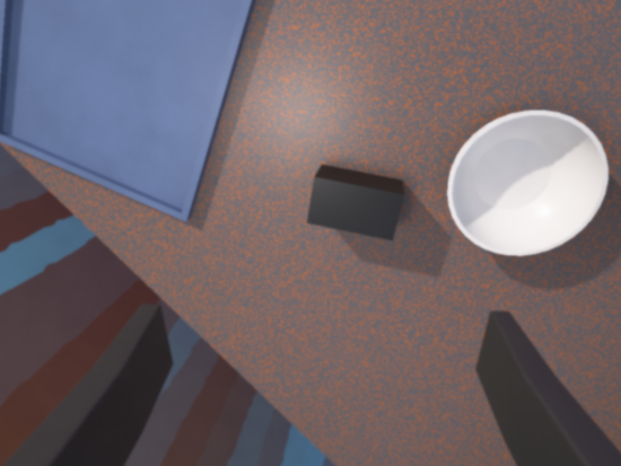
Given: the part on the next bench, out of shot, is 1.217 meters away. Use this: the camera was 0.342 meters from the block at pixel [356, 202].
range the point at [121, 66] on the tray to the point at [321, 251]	0.246 meters.
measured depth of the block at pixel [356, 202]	0.342 meters.
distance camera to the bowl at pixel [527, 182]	0.35 meters.
